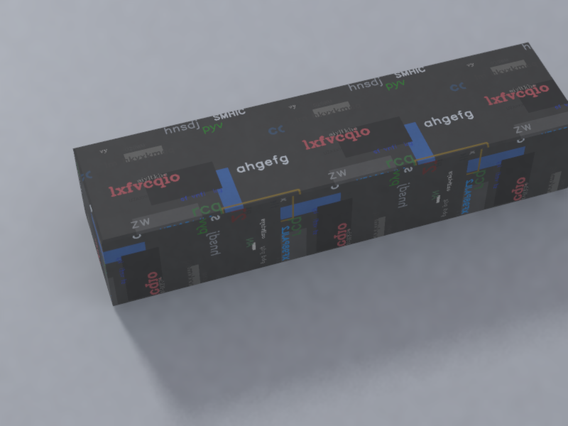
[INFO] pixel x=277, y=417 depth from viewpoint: 43 centimeters.
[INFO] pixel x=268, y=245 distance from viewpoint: 46 centimeters.
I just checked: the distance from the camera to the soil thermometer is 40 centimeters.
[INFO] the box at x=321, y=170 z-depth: 45 centimeters.
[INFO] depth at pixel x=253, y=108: 47 centimeters.
